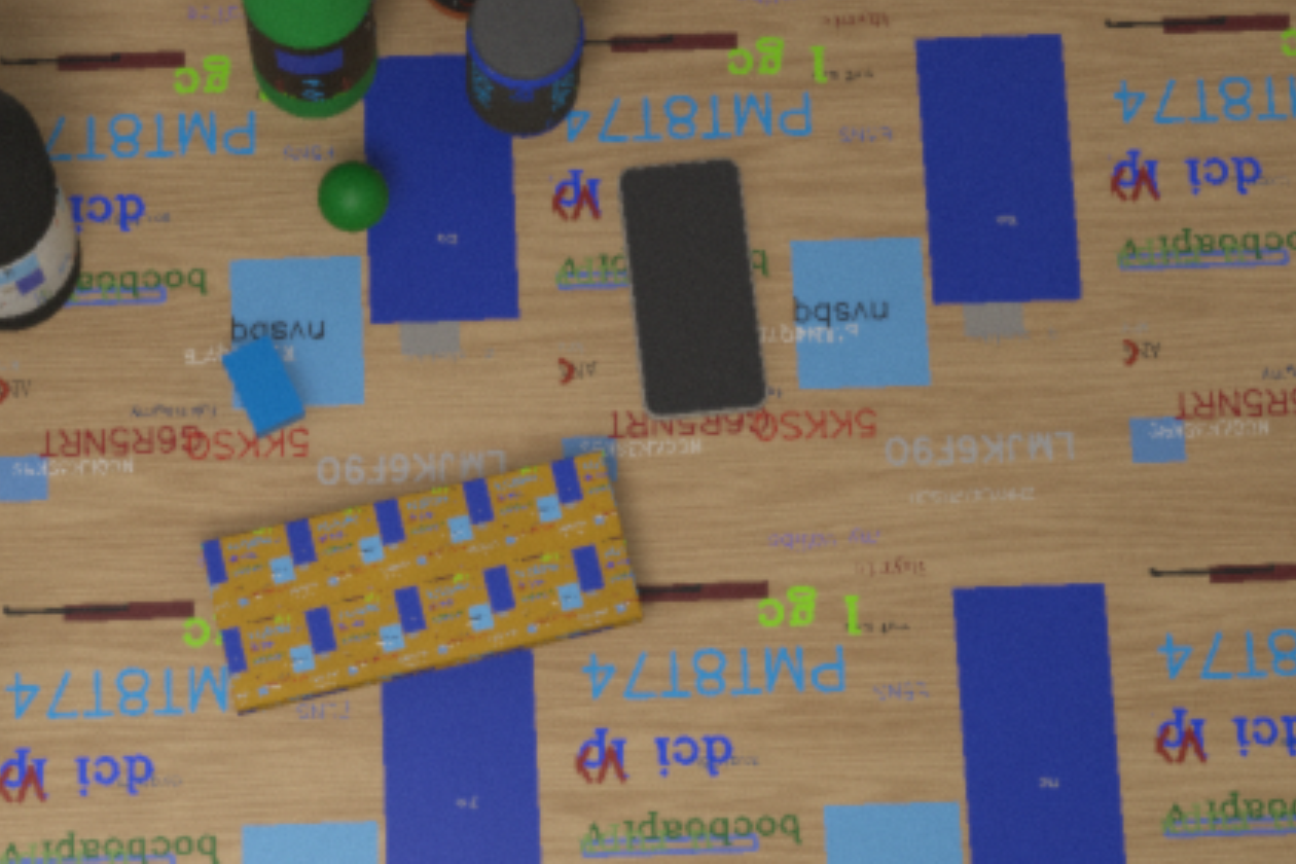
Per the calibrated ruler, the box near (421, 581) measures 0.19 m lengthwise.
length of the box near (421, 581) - 0.19 m
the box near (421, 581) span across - 0.08 m
